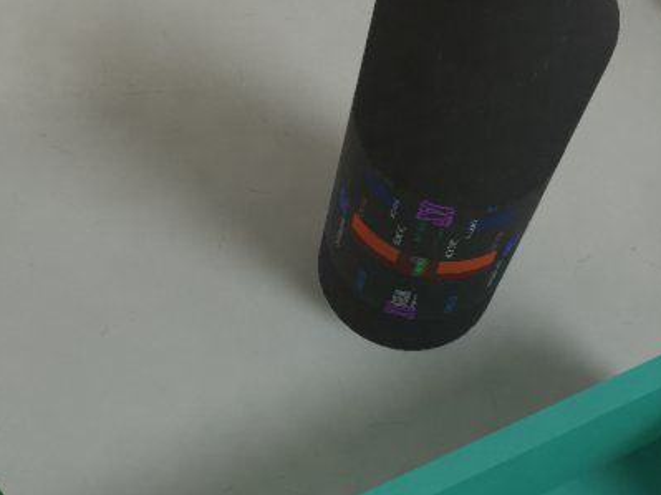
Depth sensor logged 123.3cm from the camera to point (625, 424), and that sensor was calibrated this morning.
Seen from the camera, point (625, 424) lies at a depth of 123.3cm.
